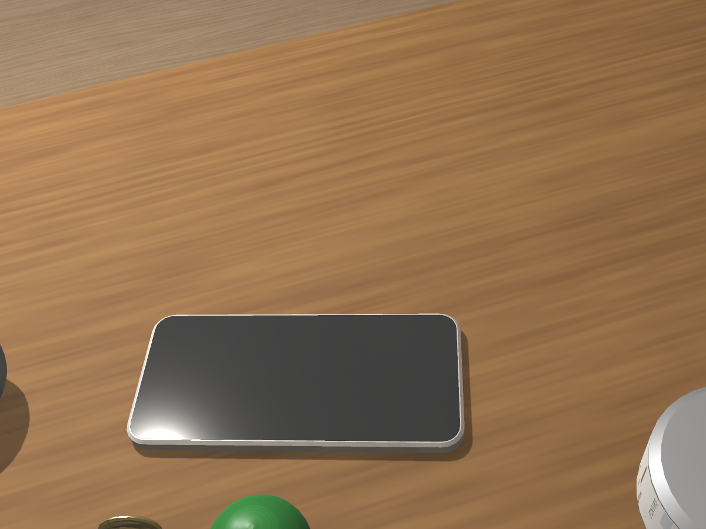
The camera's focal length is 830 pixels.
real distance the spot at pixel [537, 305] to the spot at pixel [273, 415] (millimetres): 147
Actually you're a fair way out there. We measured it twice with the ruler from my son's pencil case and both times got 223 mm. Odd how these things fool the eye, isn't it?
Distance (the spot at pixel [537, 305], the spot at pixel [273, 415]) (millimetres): 223
